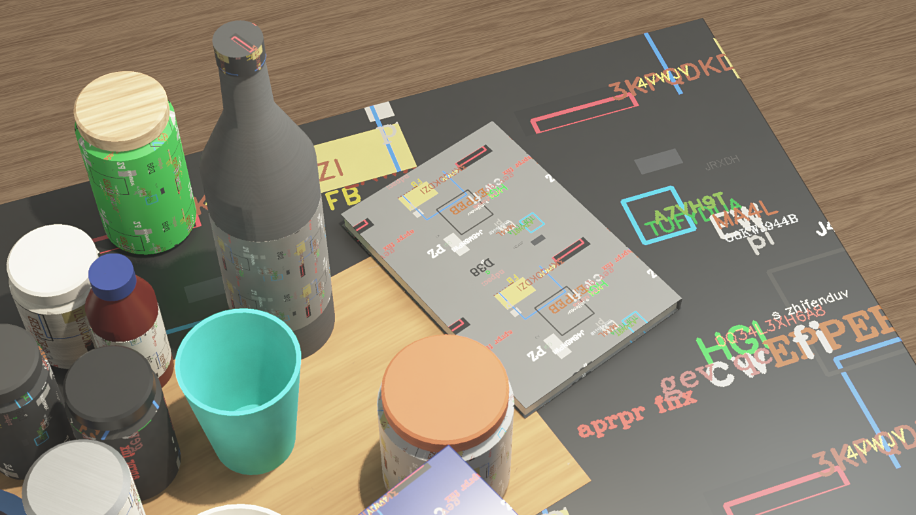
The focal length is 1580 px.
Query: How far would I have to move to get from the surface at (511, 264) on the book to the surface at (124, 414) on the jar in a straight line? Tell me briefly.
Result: Roughly 32.7 cm in a straight line.
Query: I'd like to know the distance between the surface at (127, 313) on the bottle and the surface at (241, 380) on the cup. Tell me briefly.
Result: 9.6 cm or so.
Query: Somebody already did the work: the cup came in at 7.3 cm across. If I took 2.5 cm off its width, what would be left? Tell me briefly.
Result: It works out to 4.8 cm.
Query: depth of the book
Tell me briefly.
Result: That's 112.4 cm.
